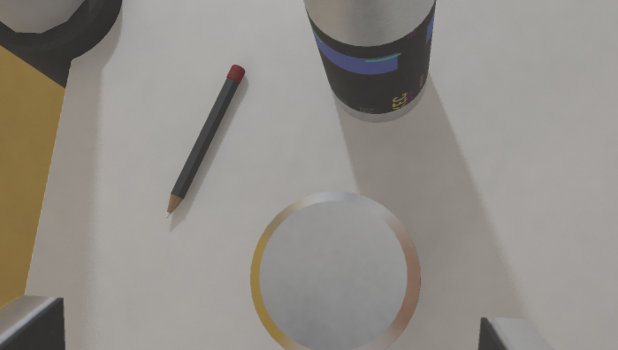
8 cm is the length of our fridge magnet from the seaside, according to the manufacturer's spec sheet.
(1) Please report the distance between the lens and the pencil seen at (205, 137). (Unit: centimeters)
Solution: It's roughly 32.3 centimeters from the lens.
